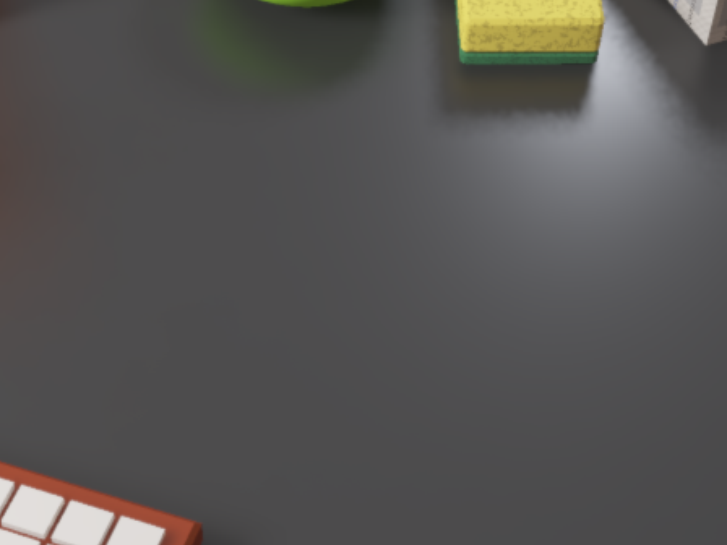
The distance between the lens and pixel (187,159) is 684mm.
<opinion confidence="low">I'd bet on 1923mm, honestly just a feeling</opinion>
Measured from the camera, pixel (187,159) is 684mm away.
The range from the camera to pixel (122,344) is 616mm.
